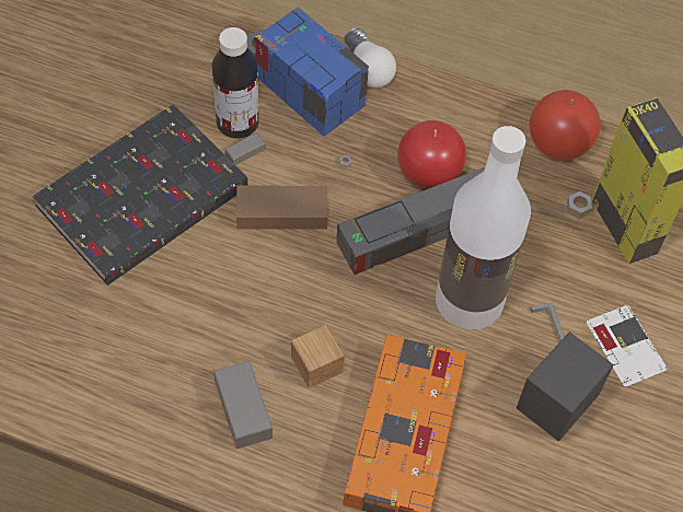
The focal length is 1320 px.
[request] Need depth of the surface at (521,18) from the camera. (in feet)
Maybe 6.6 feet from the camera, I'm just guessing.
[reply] 9.1 feet
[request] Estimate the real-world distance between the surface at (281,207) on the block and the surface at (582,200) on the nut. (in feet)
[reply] 1.1 feet
